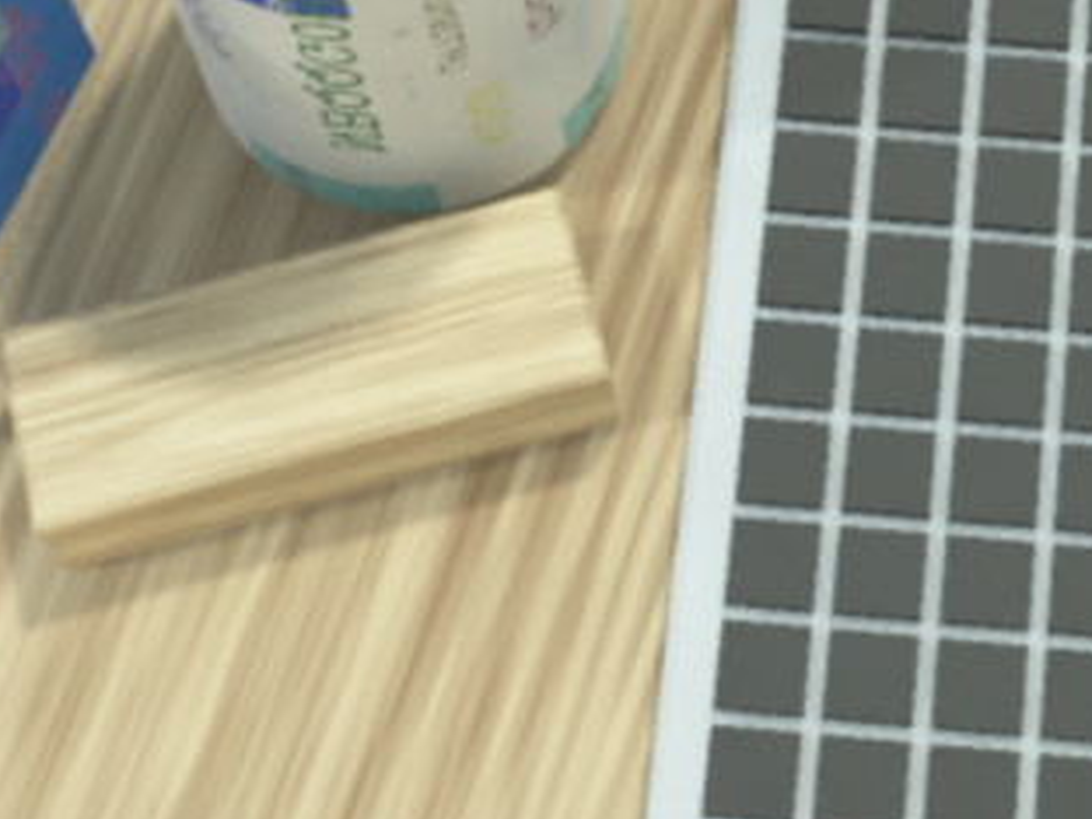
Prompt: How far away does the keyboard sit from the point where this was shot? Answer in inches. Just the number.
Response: 22.4

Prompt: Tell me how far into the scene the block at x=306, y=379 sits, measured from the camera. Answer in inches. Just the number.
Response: 22.1

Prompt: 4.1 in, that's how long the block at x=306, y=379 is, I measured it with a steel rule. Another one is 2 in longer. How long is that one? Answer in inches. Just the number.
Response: 6.1

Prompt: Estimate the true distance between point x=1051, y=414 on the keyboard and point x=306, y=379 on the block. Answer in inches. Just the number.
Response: 5.3

